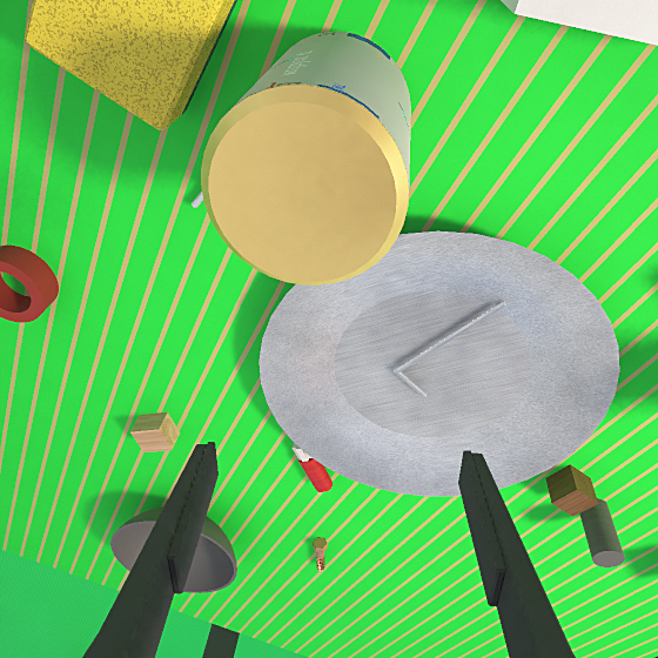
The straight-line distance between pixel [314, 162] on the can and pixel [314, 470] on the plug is 30 centimetres.
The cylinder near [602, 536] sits 40 centimetres from the camera.
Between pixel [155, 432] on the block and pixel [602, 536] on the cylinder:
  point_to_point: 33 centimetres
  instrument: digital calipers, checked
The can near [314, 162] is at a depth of 17 centimetres.
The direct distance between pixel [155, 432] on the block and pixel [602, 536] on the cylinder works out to 33 centimetres.
